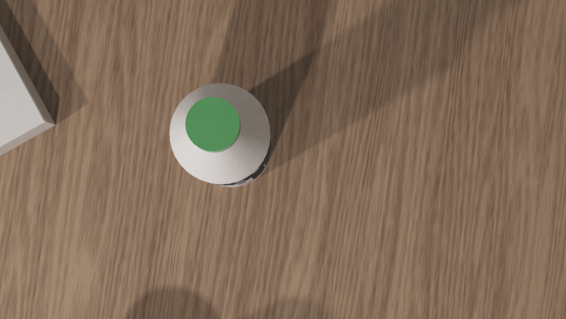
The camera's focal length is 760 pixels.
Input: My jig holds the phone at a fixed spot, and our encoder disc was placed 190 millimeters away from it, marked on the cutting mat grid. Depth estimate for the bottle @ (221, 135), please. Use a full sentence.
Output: The camera is separated from the bottle @ (221, 135) by 418 millimeters.
